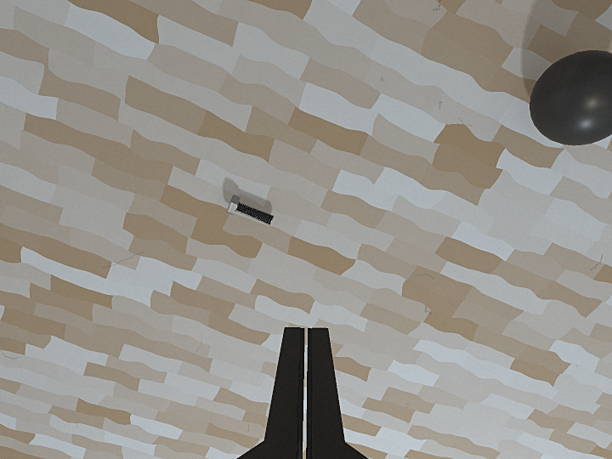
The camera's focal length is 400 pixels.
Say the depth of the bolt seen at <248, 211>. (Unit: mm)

Estimated at 209 millimeters.

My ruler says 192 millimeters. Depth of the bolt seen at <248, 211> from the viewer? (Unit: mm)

The depth is 192 millimeters.

